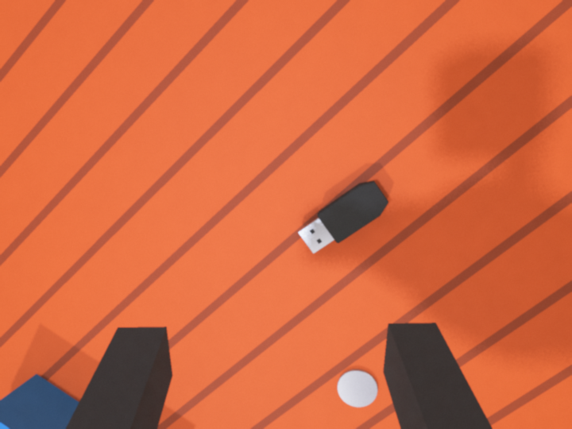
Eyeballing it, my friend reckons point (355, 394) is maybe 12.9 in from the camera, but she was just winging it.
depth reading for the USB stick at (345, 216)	7.7 in
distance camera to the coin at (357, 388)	8.5 in
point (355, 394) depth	8.5 in
